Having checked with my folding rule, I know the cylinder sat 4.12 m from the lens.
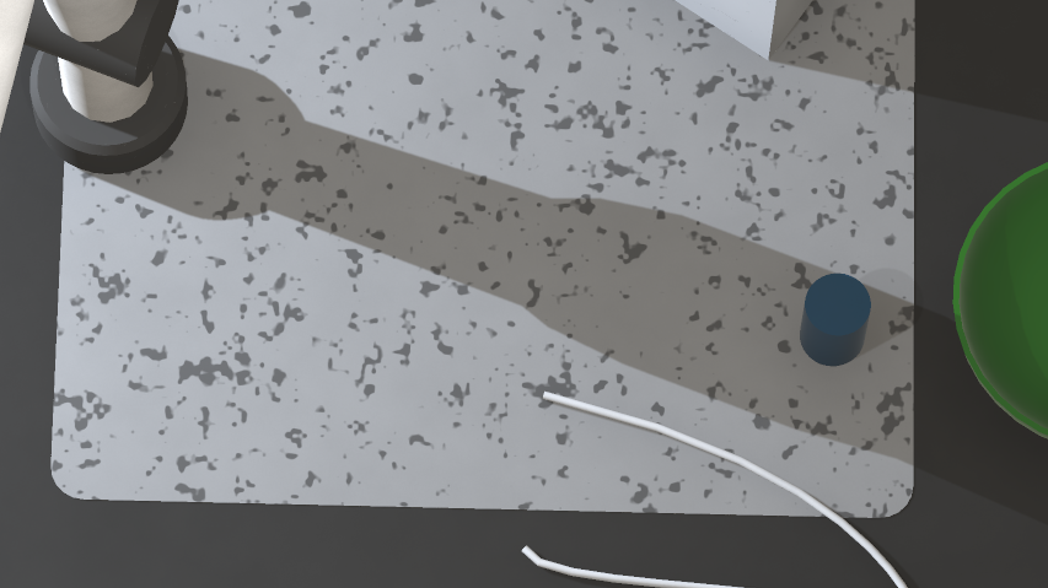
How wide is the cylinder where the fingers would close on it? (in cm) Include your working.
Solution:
Distance ≈ 412.0 cm (as stated)
Edge pixels: (802, 314), (867, 325)
Apparent span = √((867 - 802)² + (325 - 314)²) = 66 px
Focal length ≈ 6480 px
Physical span = distance · apparent span / focal length = 412.0 · 66 / 6480 = 4.2 cm
